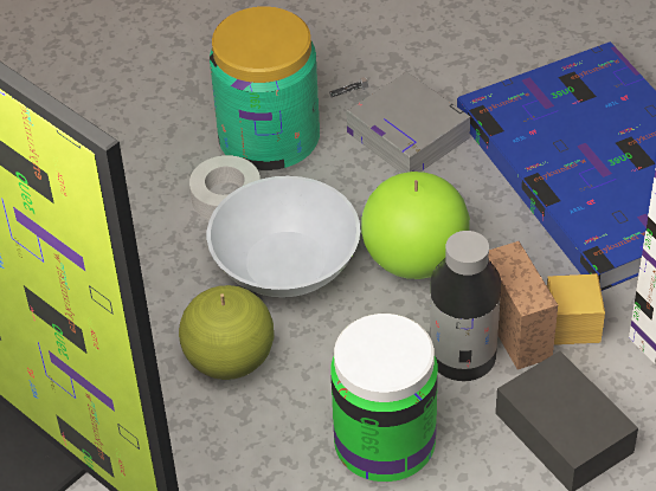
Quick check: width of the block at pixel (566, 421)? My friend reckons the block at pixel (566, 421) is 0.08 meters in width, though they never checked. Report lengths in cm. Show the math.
Depth ≈ 119.1 cm
Endpoints: (533, 451), (598, 389)
Size in pixels = √((598 - 533)² + (451 - 389)²) = 90 px
Focal length ≈ 1690 px
Actual size = depth · size in pixels / focal length = 119.1 · 90 / 1690 = 6.3 cm
